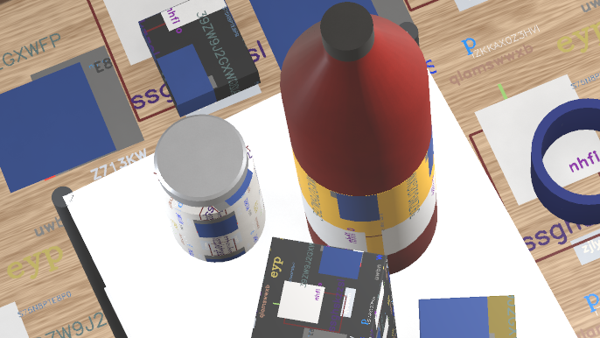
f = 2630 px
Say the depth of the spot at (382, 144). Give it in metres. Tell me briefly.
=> Roughly 1.54 m.
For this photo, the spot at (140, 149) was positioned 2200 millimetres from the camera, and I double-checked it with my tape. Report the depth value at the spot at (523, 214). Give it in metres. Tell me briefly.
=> 2.15 m.
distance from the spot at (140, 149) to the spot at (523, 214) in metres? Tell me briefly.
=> It comes to 0.32 m.
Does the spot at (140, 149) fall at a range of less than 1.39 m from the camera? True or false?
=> false
